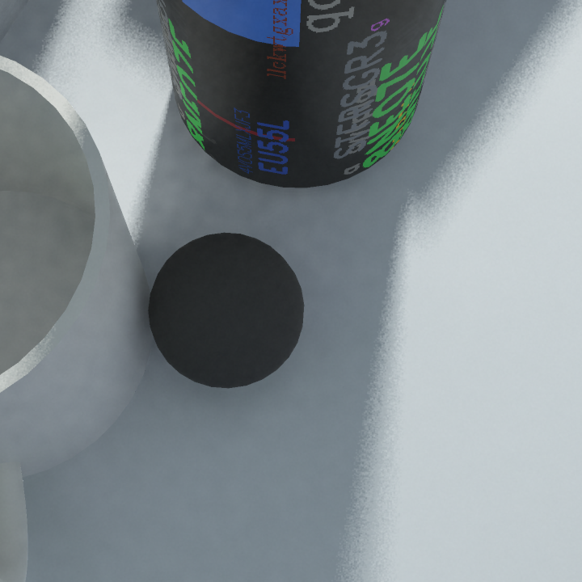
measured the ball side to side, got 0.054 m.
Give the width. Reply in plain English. 0.054 m
